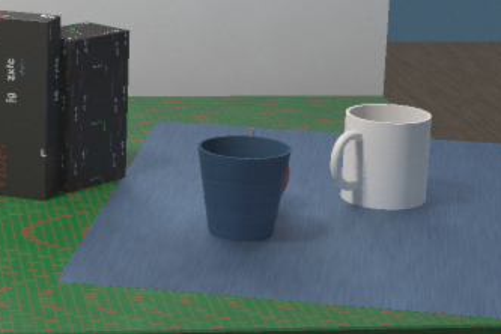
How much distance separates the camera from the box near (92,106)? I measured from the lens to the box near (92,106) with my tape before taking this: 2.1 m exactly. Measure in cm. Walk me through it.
Distance from the camera ≈ 210.0 cm (as stated)
There's nothing to calculate: the depth is 210.0 cm.
